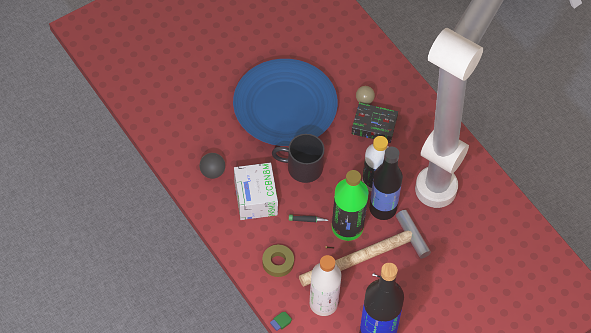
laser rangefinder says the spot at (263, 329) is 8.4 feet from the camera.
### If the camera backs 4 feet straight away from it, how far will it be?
12.4 feet

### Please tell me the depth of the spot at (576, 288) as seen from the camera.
6.9 feet

